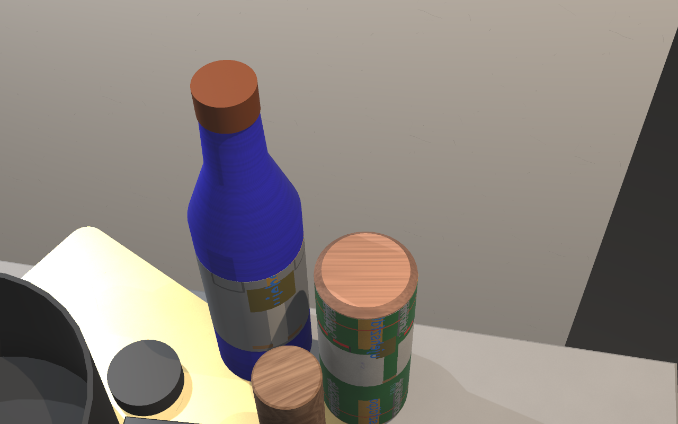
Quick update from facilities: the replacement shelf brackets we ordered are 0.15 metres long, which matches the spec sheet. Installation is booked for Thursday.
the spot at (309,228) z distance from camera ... 1.1 metres
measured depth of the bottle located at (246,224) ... 0.46 metres
